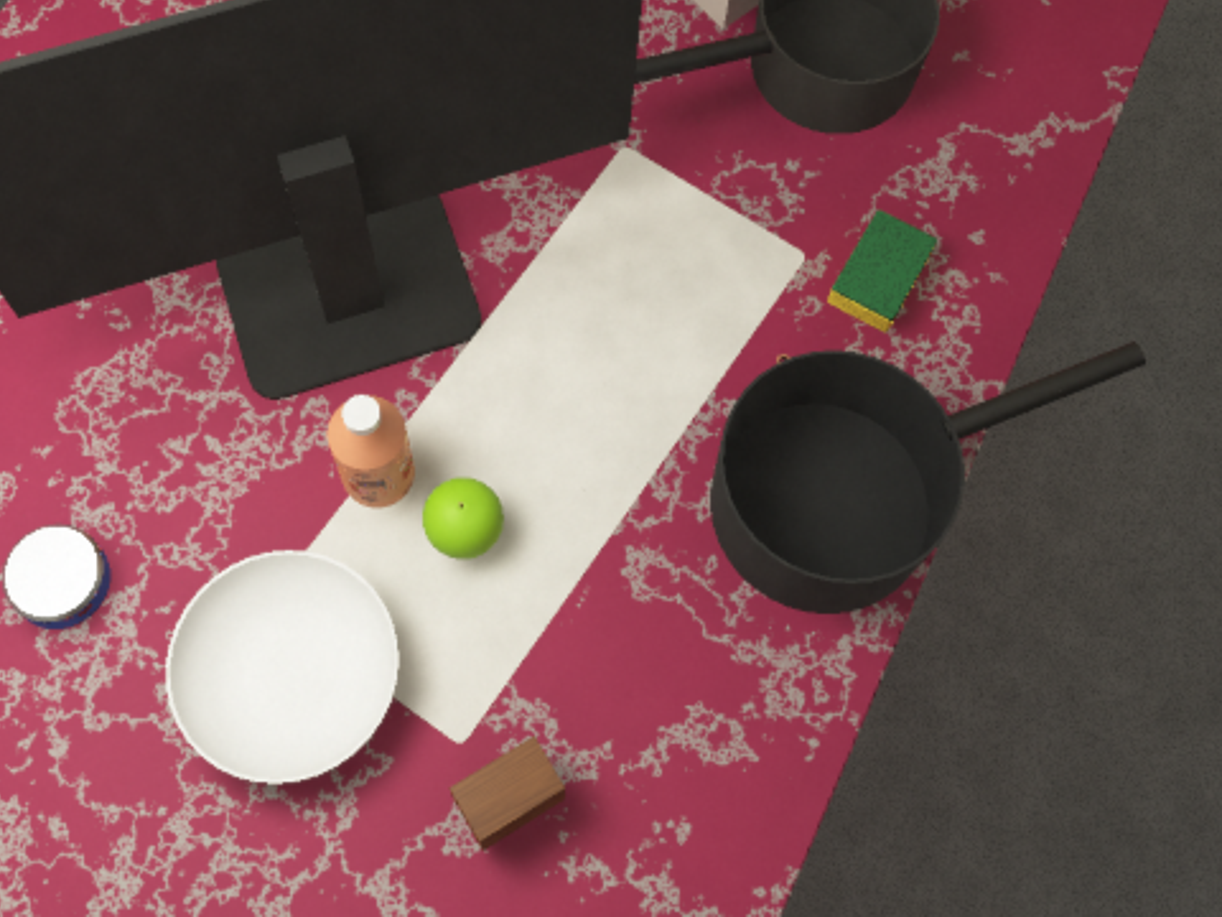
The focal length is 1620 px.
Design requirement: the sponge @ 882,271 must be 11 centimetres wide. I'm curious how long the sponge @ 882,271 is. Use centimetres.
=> About 10 centimetres.
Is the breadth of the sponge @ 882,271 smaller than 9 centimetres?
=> Yes.
